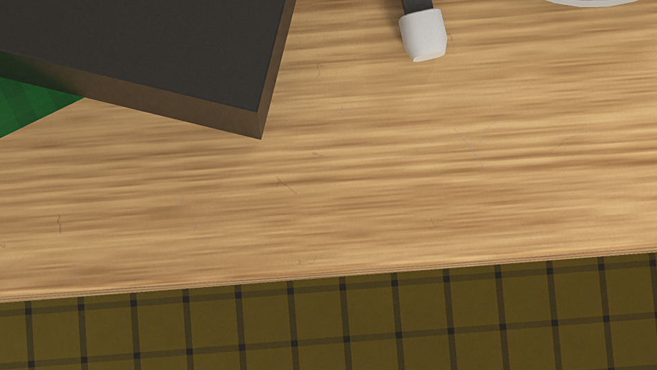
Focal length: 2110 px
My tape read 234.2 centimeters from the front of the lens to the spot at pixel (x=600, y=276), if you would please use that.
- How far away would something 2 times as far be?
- Going by the figure you gave, it's 468.4 centimeters.
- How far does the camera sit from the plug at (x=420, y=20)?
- That's 134.6 centimeters.
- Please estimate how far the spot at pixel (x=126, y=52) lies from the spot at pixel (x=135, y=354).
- 109.7 centimeters
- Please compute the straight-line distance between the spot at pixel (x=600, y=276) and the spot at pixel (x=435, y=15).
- I get 104.3 centimeters.
